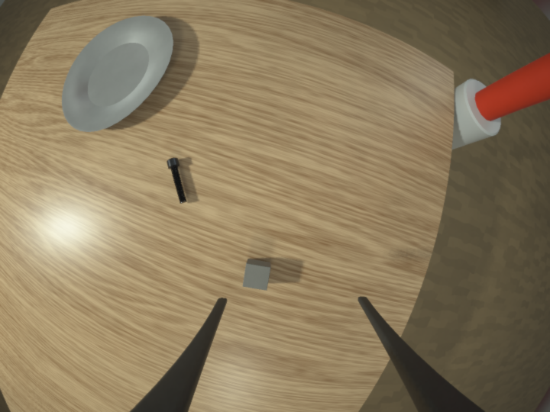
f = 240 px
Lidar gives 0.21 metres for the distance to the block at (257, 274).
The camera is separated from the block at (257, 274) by 0.21 metres.
